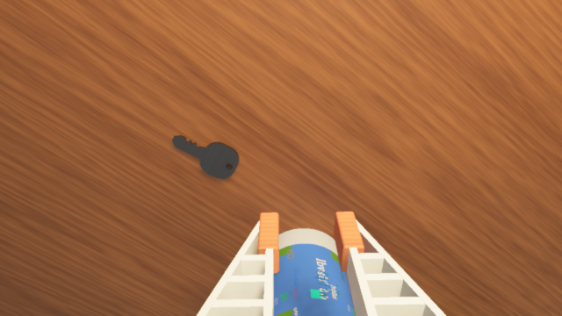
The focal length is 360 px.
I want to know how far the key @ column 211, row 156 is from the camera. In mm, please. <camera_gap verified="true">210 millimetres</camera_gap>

210 millimetres

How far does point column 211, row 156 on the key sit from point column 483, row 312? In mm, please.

~231 millimetres

